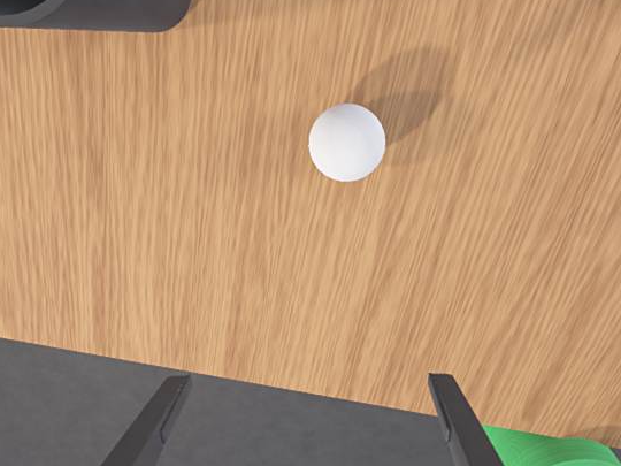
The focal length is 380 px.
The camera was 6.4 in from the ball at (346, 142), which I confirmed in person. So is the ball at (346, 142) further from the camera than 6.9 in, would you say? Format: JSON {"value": false}
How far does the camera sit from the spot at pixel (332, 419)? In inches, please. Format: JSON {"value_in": 50.9}
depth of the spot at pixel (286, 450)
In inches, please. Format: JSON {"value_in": 53.4}
